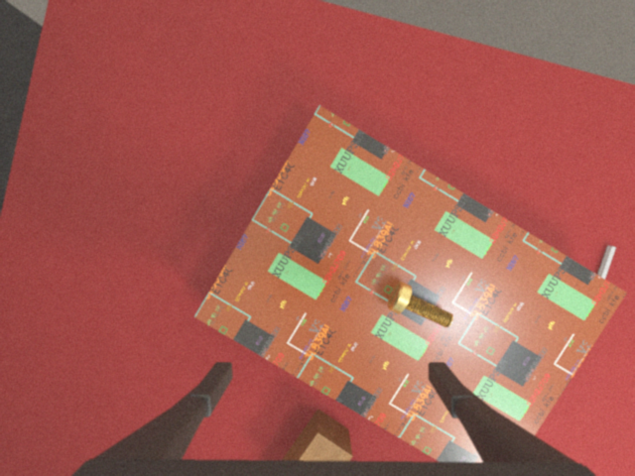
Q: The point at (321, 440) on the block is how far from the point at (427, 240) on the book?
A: approximately 0.15 metres
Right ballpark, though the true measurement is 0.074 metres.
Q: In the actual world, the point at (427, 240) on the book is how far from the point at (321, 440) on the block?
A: 0.074 metres
